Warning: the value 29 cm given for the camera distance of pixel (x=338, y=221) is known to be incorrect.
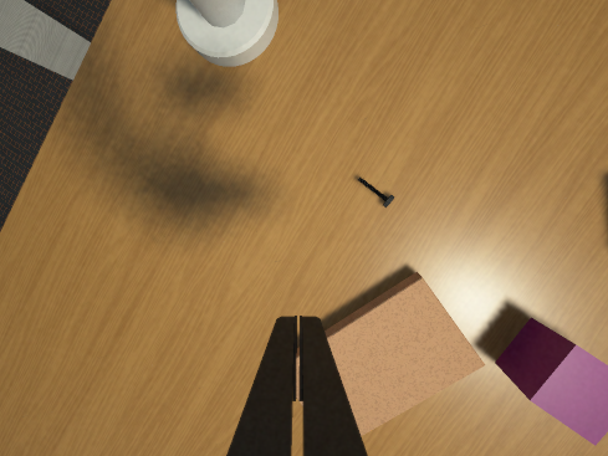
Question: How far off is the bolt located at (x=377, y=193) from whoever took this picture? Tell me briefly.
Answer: I'd say 24.9 cm.

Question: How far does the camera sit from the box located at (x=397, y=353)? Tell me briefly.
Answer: Its depth is about 24.2 cm.

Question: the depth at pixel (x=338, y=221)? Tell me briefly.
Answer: Roughly 26.3 cm.

